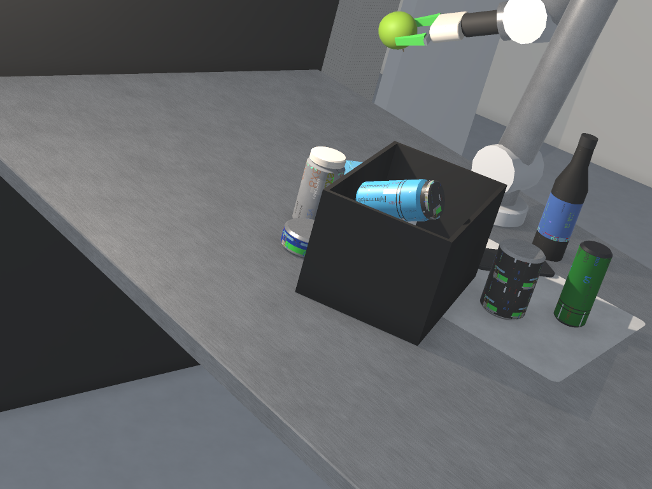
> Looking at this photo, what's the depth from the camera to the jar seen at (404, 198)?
Roughly 1.63 m
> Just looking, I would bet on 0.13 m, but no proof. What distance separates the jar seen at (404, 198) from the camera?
Roughly 1.63 m
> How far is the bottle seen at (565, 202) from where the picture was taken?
Roughly 1.98 m
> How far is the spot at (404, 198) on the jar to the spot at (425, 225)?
Roughly 0.27 m
